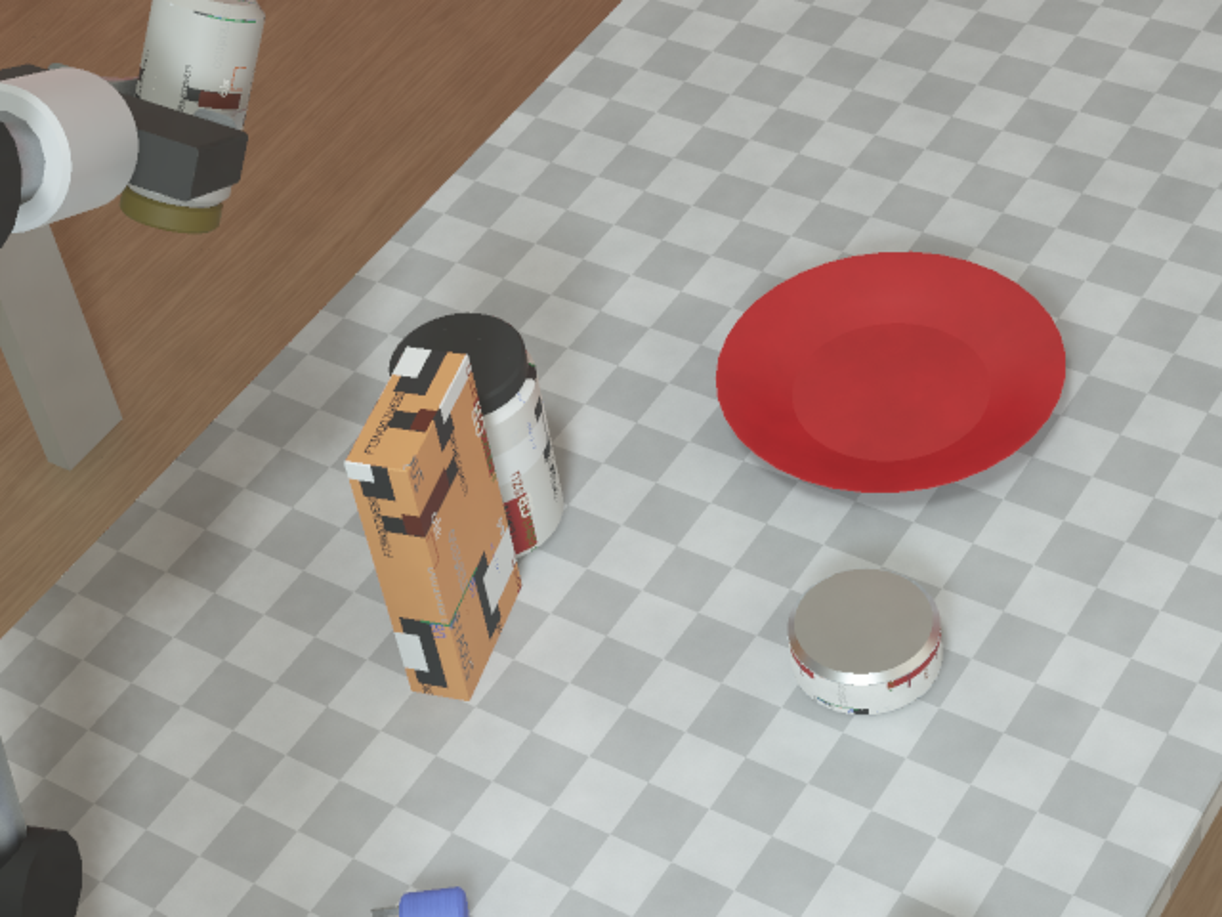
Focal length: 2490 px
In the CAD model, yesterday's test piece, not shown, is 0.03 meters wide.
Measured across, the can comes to 0.08 meters.
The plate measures 0.21 meters across.
